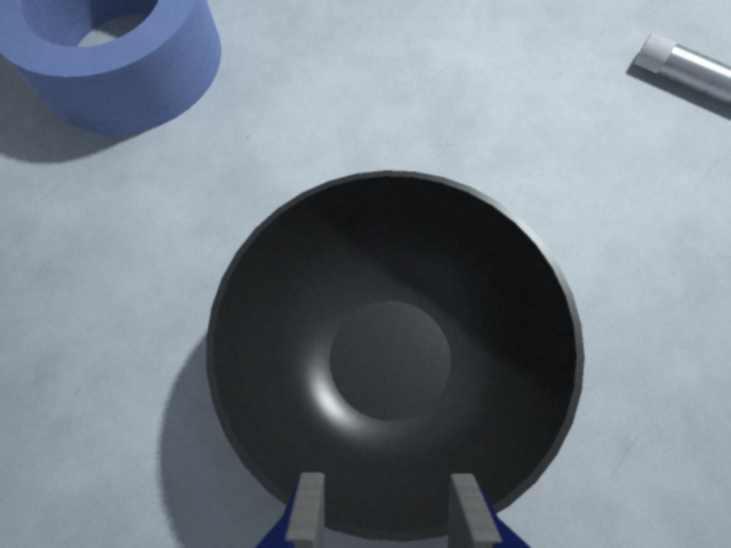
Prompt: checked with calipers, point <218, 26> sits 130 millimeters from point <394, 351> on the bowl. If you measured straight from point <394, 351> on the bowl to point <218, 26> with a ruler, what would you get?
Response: 130 millimeters

